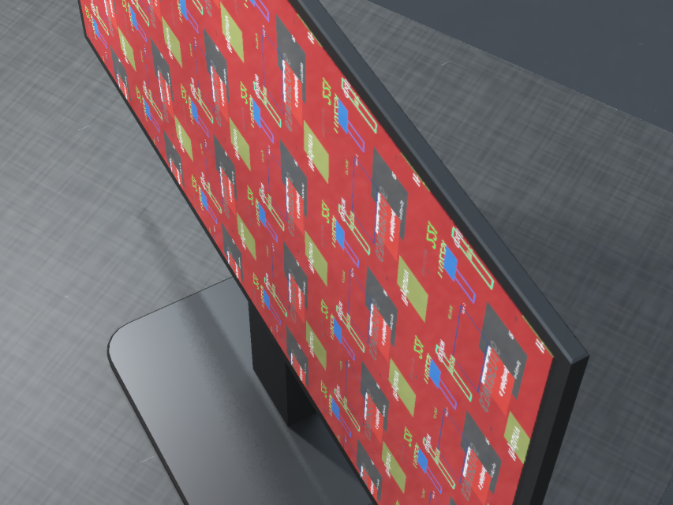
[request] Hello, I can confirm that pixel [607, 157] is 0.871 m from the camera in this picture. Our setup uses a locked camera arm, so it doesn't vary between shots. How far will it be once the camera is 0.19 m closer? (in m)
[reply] 0.681
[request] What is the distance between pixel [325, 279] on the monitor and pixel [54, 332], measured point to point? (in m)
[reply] 0.297
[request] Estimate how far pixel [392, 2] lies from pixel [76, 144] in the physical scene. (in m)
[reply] 0.876
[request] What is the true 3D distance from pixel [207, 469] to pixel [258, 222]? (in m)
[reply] 0.19
